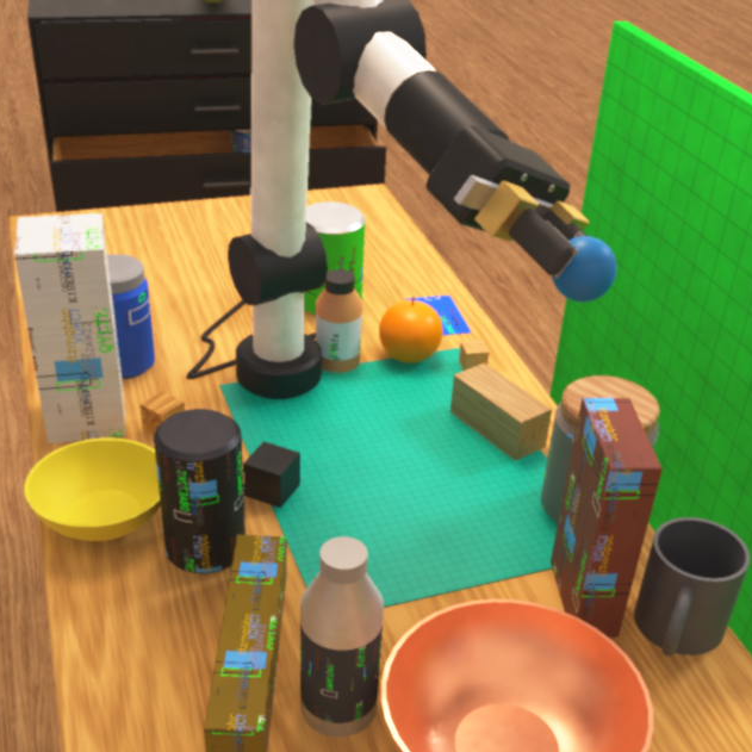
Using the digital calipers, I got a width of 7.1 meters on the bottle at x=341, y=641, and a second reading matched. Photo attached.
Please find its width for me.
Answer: It looks closer to 0.052 meters, so I'd double-check that 7.1 meters.
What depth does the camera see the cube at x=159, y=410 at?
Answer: Around 0.988 meters
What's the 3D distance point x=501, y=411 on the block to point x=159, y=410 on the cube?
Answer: Around 0.317 meters
